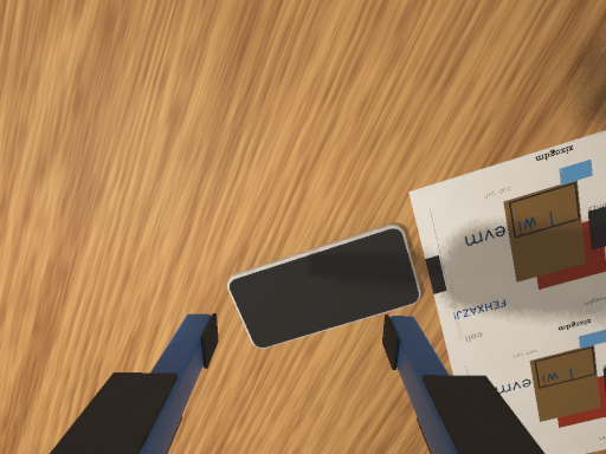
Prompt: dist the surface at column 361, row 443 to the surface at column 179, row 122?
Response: 325 mm

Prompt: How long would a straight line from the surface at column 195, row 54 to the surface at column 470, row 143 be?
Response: 202 mm

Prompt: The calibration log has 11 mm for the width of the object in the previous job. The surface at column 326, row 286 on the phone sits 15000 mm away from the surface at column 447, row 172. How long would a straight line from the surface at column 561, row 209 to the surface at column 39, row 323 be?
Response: 433 mm

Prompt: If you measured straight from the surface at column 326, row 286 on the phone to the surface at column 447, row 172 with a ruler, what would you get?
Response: Roughly 126 mm. The 15000 mm figure must have the wrong number or unit.

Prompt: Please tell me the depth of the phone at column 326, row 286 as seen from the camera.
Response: 252 mm

